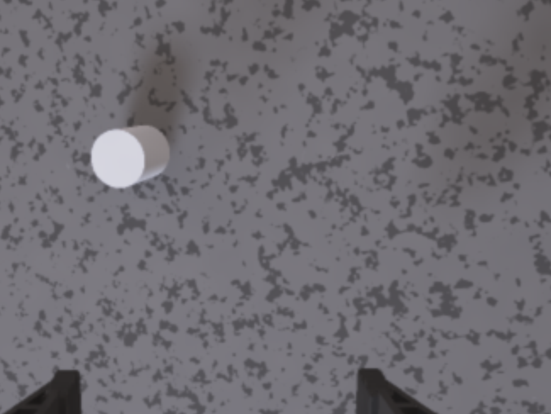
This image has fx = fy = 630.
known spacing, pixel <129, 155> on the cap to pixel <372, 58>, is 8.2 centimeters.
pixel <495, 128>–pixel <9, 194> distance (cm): 17.4
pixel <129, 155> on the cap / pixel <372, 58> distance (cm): 8.2
